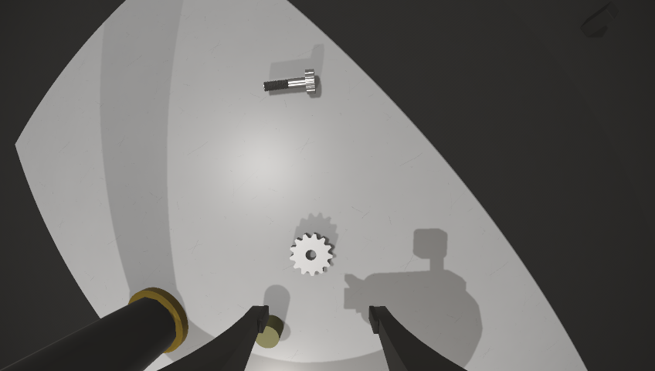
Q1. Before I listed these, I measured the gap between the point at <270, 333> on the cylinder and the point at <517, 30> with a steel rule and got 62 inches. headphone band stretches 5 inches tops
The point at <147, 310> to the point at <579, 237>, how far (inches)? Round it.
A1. About 65 inches.

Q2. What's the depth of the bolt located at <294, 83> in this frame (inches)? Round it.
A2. About 15 inches.

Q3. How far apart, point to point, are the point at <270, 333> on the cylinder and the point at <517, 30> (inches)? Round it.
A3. 62 inches.

